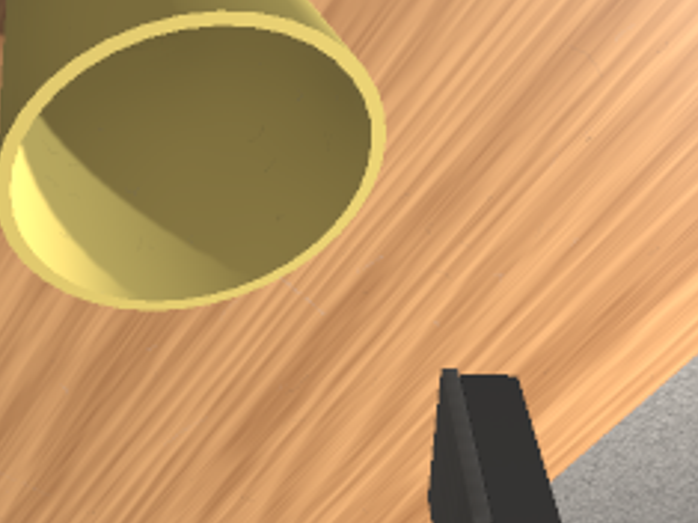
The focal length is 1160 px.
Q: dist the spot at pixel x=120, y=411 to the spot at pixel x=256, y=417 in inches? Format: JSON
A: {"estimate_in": 2.2}
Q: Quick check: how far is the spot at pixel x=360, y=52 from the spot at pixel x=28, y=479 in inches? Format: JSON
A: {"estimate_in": 8.2}
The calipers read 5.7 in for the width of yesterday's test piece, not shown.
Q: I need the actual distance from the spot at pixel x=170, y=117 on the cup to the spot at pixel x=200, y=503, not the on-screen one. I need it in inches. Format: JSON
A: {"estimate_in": 9.1}
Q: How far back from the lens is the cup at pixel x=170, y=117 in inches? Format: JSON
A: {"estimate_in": 11}
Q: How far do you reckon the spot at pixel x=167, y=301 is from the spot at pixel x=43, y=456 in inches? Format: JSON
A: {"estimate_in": 7.3}
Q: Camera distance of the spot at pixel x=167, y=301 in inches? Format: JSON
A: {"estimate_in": 9.9}
